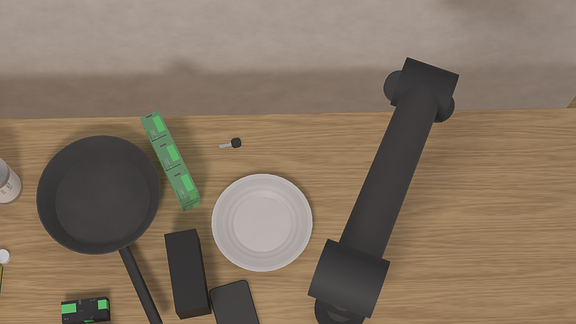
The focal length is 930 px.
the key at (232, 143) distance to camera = 1.9m
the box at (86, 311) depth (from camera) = 1.7m
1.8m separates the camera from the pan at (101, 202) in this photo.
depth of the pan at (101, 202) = 1.8m
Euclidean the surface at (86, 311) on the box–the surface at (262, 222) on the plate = 0.4m
